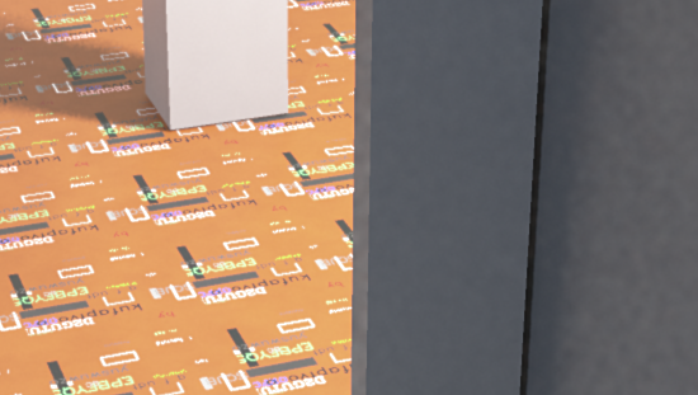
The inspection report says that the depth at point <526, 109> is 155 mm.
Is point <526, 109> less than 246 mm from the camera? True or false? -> True.
